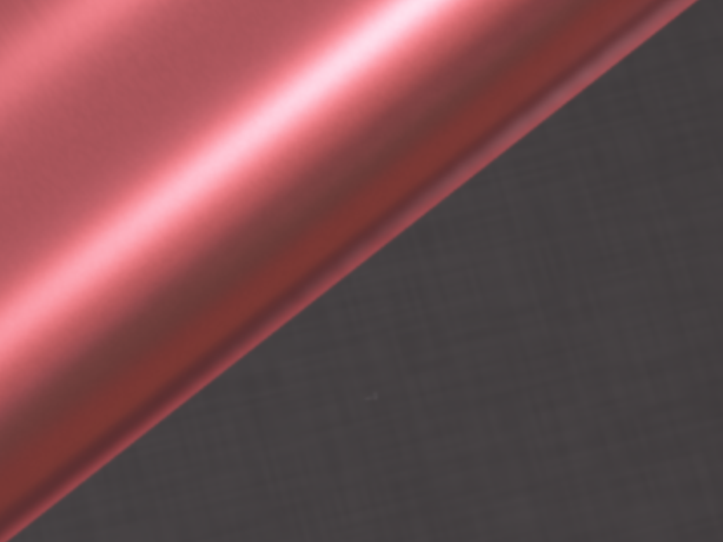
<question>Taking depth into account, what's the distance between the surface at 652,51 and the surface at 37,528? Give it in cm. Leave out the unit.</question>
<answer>17</answer>
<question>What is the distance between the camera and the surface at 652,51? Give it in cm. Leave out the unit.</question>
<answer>109</answer>
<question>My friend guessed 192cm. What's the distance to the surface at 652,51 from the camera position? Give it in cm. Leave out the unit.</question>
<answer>109</answer>
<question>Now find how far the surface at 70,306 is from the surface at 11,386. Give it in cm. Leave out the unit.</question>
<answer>1</answer>
